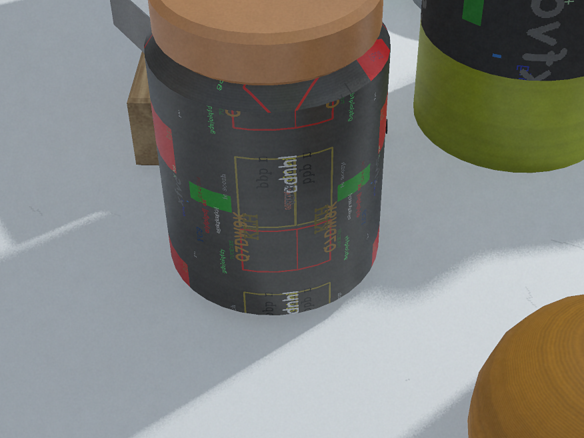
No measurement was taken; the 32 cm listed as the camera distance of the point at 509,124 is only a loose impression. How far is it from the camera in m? 0.34 m
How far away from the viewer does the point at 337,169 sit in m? 0.264 m
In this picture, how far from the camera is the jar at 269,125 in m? 0.247 m
